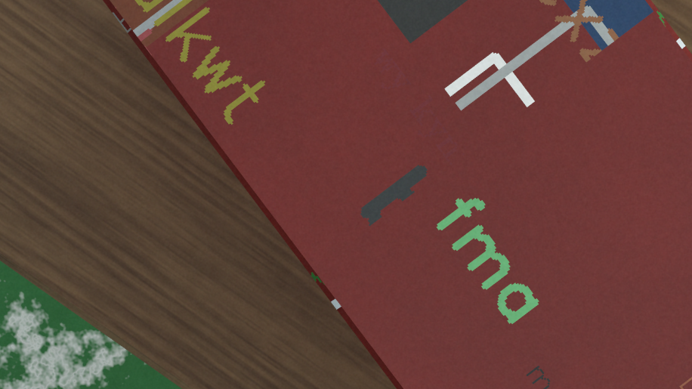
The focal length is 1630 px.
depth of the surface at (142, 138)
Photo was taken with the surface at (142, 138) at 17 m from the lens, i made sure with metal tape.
Roughly 16.7 inches. The 17 m figure must have the wrong number or unit.

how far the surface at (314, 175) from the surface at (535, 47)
roughly 1.4 inches

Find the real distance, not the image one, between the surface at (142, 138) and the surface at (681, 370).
roughly 9.1 inches

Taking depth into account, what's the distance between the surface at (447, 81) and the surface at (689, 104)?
roughly 1.3 inches

